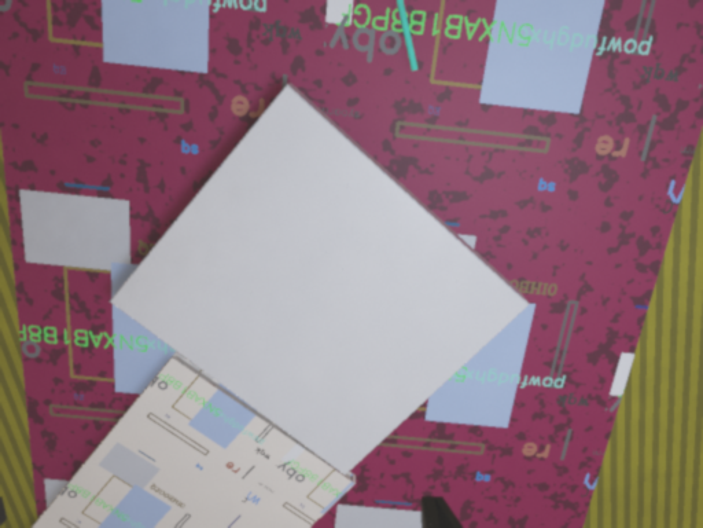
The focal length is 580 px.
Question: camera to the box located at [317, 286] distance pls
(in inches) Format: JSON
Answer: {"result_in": 13.7}

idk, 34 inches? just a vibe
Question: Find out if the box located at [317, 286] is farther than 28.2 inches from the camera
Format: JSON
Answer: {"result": false}

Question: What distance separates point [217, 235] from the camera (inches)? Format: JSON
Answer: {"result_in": 13.3}

